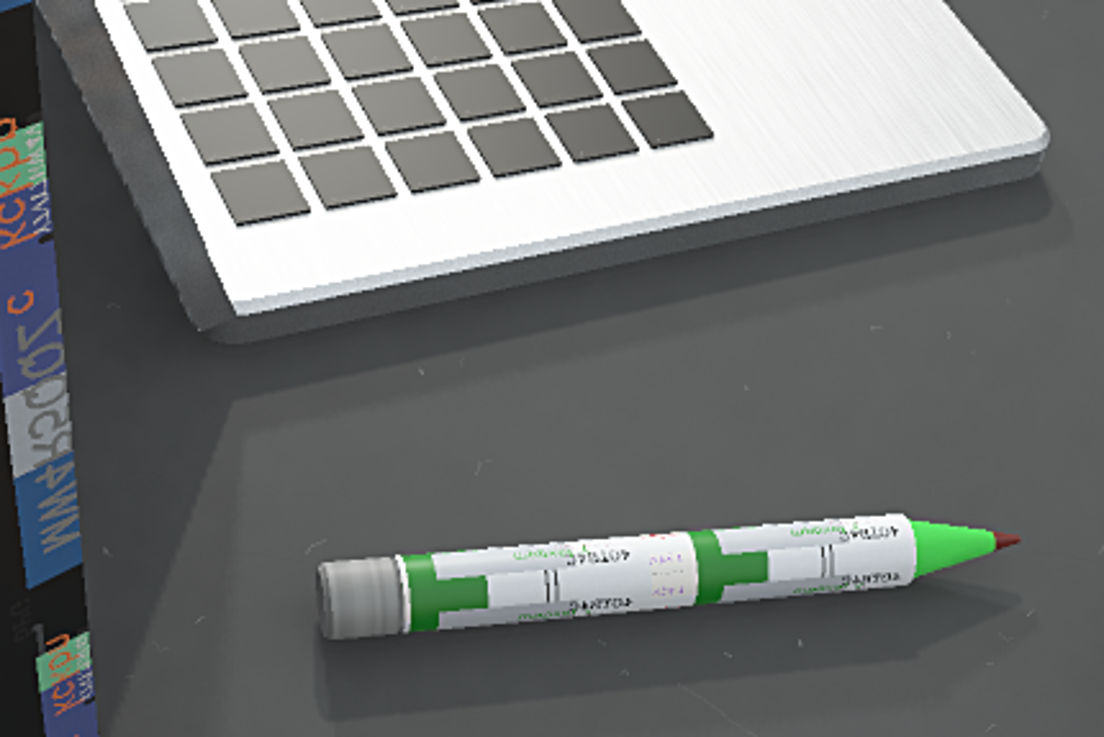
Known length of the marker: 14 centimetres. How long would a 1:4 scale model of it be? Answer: That would be 3.5 centimetres.
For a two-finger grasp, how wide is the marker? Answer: 1.4 centimetres wide.
